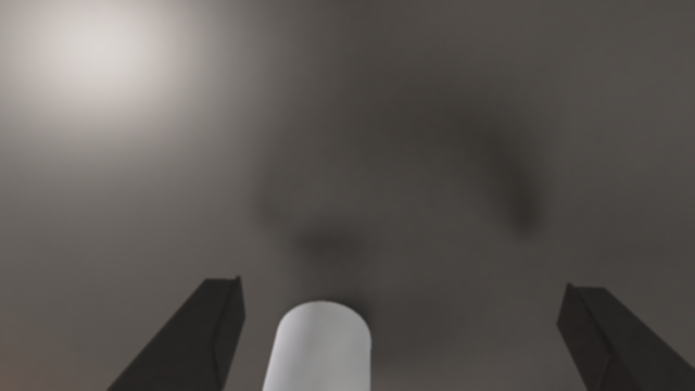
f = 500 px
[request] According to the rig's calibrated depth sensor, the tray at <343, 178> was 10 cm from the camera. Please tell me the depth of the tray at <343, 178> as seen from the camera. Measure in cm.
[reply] 10 centimeters
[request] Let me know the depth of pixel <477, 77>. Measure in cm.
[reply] 9 centimeters
